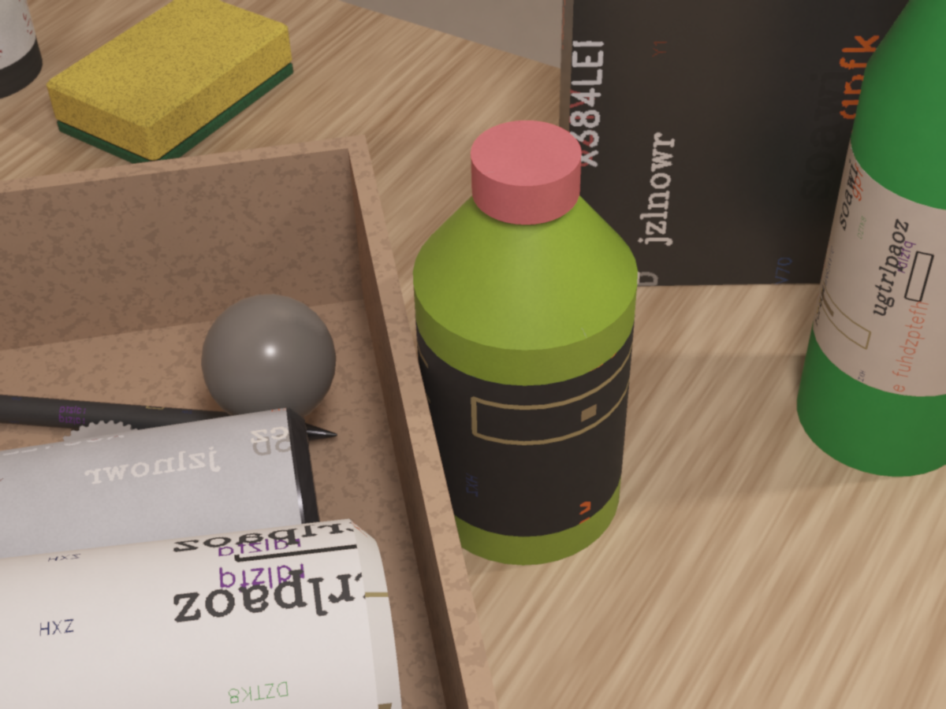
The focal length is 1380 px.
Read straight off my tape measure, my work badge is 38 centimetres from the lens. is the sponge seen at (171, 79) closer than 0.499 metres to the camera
No
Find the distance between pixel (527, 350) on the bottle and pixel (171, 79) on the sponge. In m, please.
Approximately 0.297 metres.
